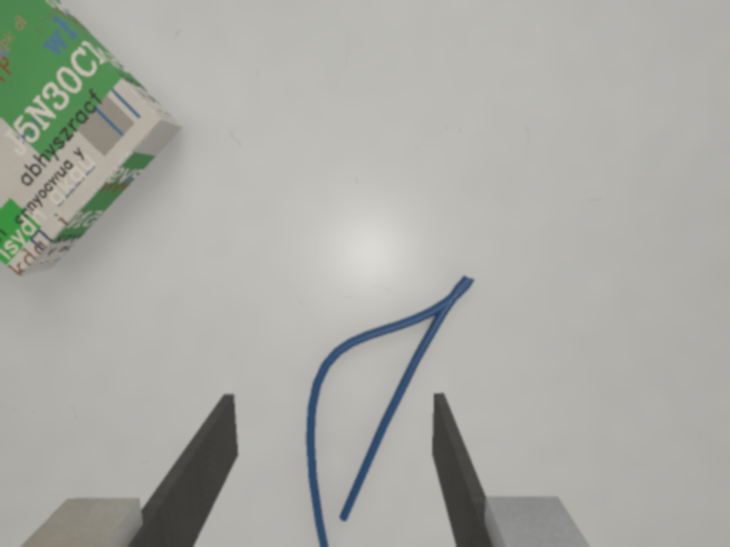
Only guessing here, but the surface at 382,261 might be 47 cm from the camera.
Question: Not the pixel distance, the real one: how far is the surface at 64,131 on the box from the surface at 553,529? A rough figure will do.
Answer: Roughly 27 cm in a straight line.

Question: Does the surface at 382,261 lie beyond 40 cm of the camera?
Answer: No

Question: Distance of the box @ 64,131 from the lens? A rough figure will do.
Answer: Looks like 22 cm.

